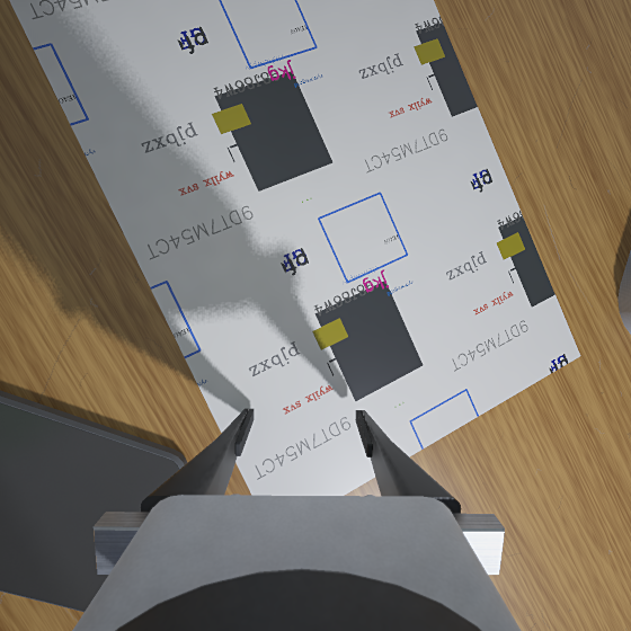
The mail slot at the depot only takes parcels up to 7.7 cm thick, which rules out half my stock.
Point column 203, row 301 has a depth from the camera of 15.7 cm.
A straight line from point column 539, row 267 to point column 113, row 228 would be 23.8 cm long.
